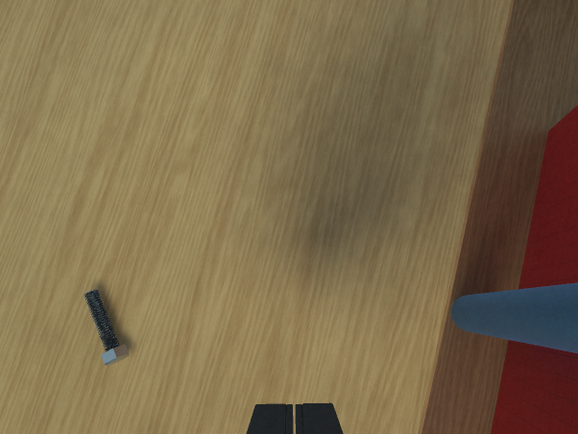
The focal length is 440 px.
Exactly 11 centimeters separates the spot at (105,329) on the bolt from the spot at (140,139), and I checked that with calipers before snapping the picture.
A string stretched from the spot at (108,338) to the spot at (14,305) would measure 6.6 centimeters.
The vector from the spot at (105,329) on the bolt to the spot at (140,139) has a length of 11 centimeters.
